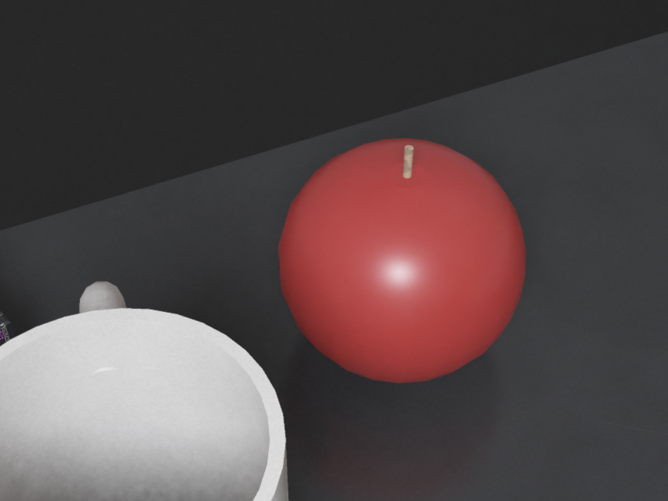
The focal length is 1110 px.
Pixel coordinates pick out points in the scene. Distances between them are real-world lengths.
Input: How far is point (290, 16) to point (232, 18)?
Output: 0.091 m
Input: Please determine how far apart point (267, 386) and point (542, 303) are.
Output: 0.175 m
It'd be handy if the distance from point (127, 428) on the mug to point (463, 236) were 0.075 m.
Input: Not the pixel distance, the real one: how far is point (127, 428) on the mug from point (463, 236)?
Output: 0.107 m
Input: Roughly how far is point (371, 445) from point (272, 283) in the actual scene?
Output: 0.074 m
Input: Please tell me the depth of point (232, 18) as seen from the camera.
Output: 1.762 m
